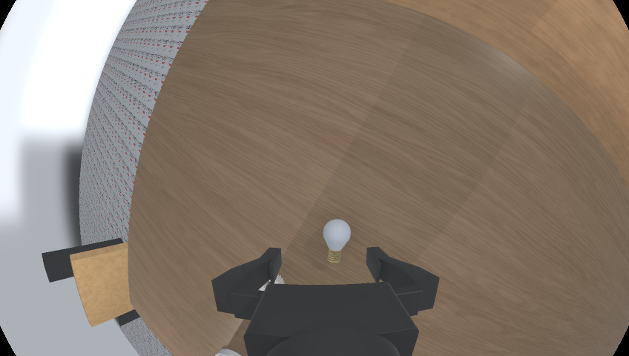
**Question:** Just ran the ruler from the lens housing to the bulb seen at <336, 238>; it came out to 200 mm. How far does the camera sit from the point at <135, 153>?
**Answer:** 1426 mm

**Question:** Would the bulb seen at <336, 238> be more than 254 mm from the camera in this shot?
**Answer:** no

